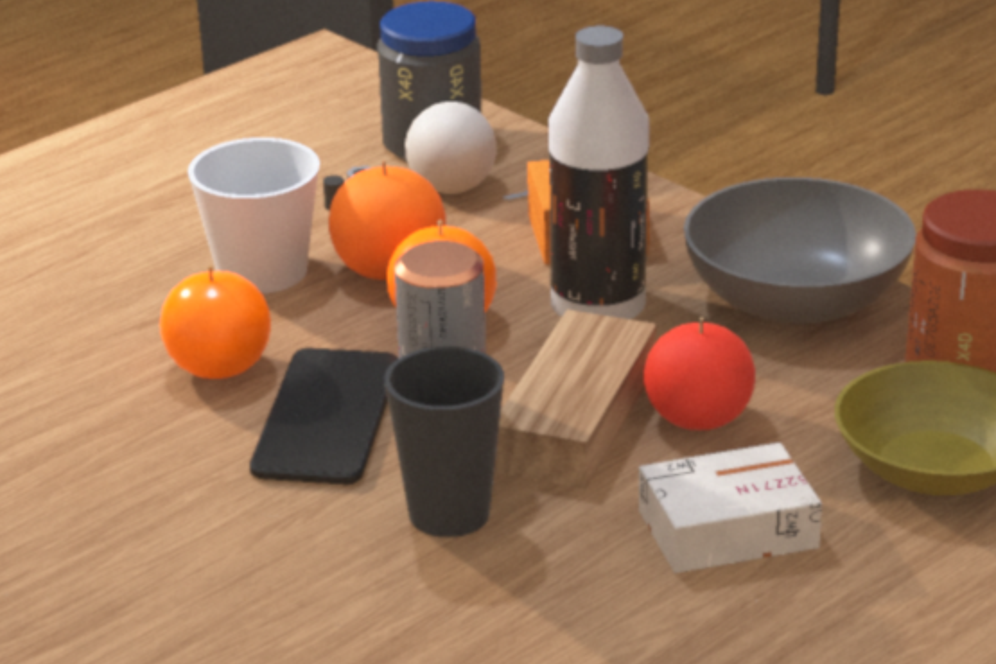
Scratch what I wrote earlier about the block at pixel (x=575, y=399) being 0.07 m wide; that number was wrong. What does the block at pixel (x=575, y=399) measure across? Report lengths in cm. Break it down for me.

Depth: about 150.0 cm
Opposite edges: (528, 370), (621, 424)
Apparent size = sqrt((621 - 528)^2 + (424 - 370)^2) = 108 px
Focal length: about 2430 px
Real size = depth * apparent size / focal length = 150.0 * 108 / 2430 = 6.7 cm
